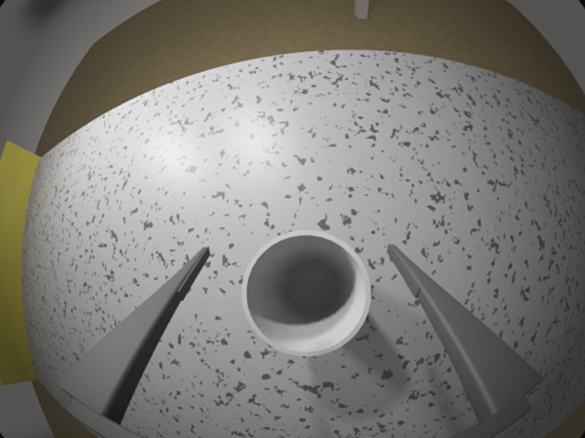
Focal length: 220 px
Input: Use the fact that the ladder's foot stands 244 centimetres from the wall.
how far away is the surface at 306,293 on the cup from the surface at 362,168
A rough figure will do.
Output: 14 centimetres
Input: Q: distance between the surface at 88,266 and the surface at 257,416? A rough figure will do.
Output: 34 centimetres
